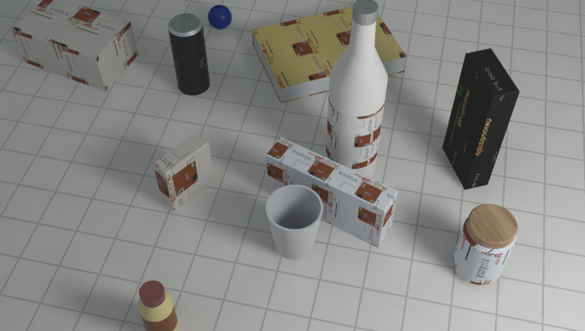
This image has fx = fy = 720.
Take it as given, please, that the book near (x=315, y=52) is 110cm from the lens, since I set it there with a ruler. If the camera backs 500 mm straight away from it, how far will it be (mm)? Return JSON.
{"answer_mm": 1600}
